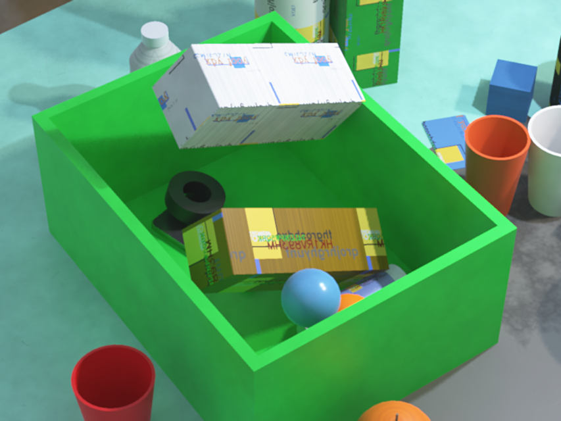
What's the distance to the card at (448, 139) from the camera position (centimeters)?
176 cm
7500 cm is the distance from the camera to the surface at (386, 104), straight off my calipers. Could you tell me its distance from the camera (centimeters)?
7500 cm can't be right. It looks like about 181 cm.
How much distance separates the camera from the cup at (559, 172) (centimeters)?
162 cm
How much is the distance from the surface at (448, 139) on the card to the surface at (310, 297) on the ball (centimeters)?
42 cm
